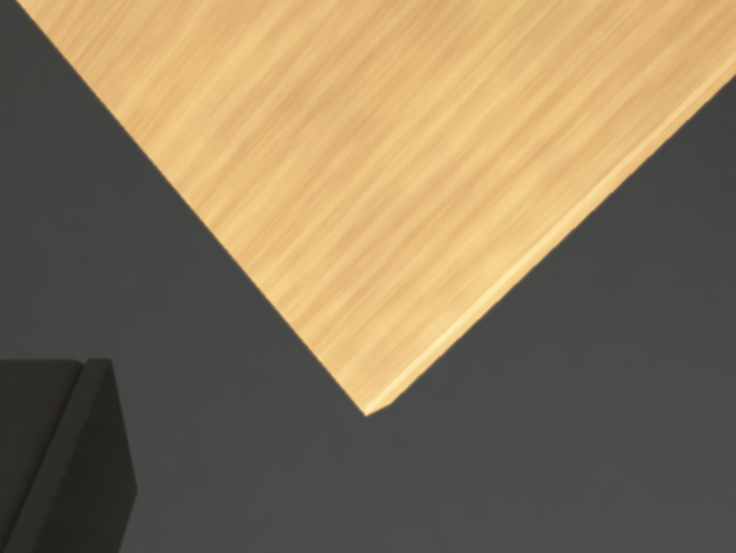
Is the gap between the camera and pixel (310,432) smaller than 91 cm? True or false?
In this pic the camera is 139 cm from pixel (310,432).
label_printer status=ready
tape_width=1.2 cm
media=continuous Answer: False
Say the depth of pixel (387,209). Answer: Around 41 cm
